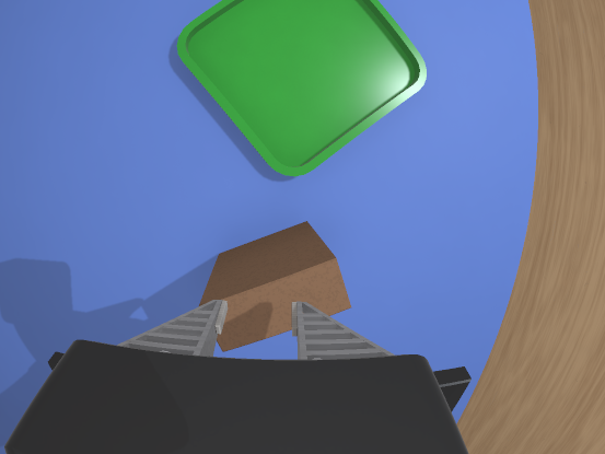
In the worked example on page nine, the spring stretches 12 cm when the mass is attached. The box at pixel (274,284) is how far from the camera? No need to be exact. 13 cm
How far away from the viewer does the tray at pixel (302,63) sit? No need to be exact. 18 cm
